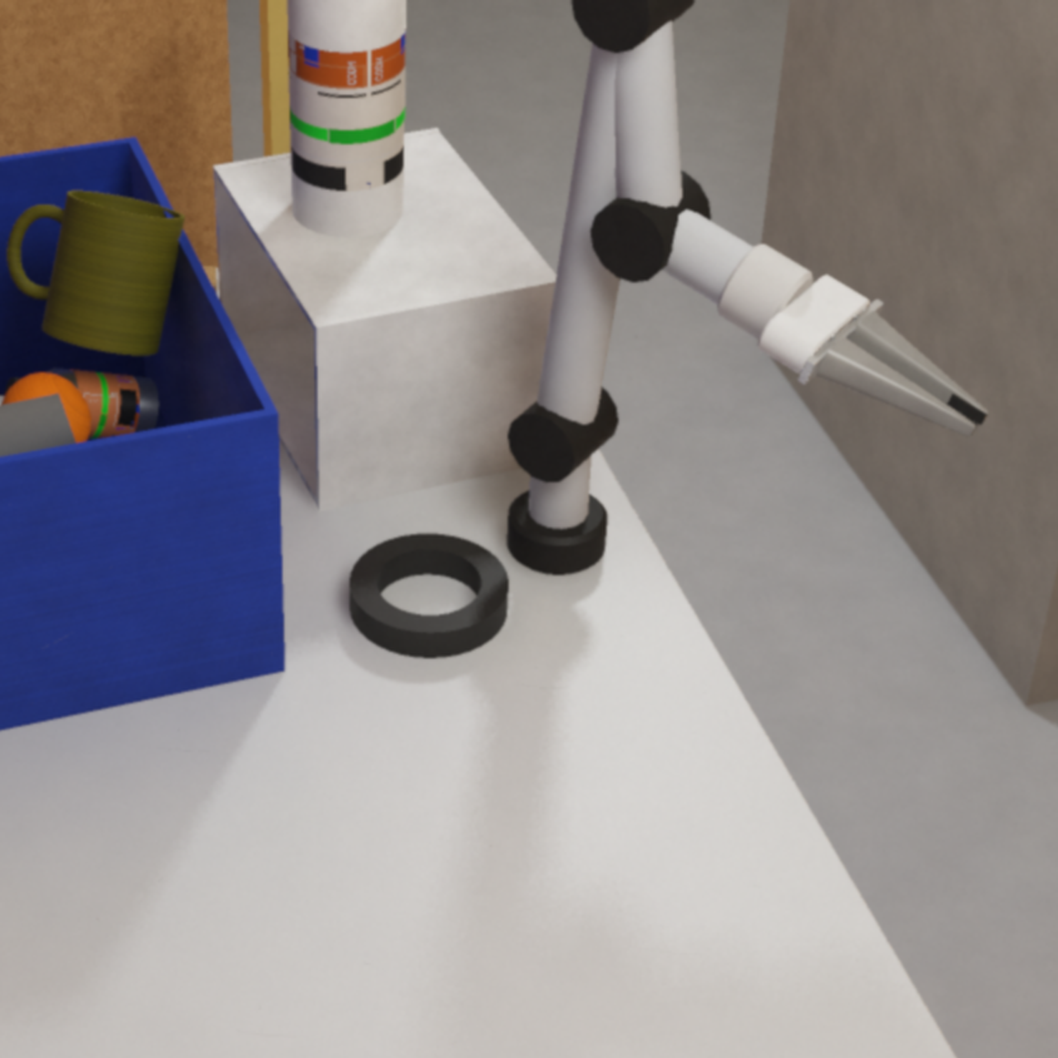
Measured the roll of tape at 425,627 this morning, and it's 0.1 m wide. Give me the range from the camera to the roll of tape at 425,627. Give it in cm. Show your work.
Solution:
Real size = 10.0 cm (as stated)
Edge pixels: (350, 595), (508, 595)
Size in pixels = 508 − 350 = 158 px
Focal length ≈ 2330 px
Distance = focal length × real size / size in pixels = 2330 × 10.0 / 158 = 147.5 cm
